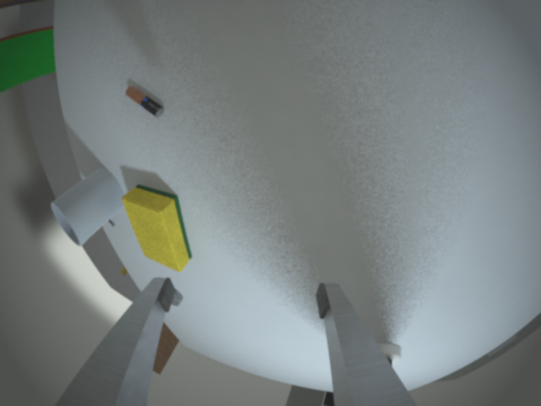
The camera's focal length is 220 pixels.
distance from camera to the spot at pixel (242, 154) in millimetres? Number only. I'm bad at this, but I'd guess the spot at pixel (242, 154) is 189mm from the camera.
165

